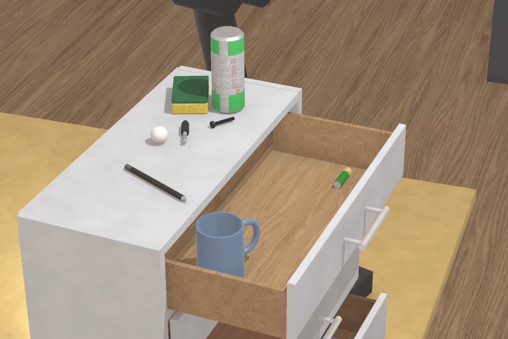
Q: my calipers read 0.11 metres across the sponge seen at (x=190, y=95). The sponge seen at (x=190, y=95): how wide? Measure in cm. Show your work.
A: Real span = 11.0 cm (from the question)
Answer: 11.0 cm
